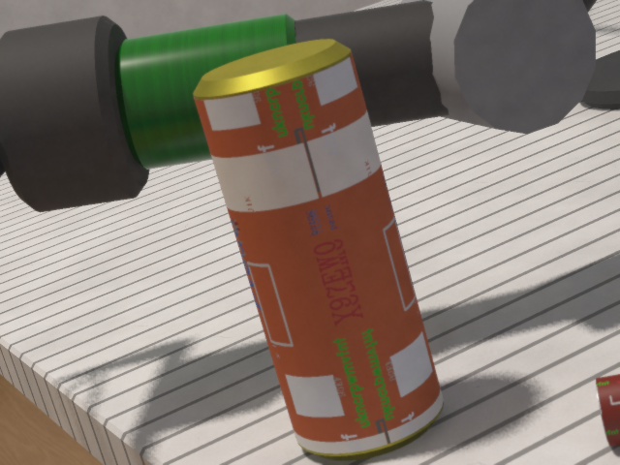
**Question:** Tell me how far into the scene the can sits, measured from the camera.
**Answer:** 41.9 centimeters.

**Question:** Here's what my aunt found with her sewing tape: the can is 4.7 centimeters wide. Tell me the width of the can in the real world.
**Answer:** 4.7 centimeters.

